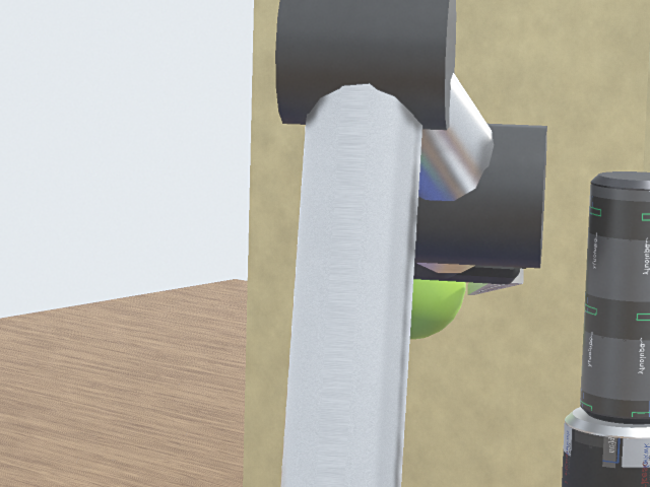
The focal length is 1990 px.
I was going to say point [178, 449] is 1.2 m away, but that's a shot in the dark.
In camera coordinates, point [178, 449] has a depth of 4.87 m.
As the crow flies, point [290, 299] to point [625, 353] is 2.679 m.
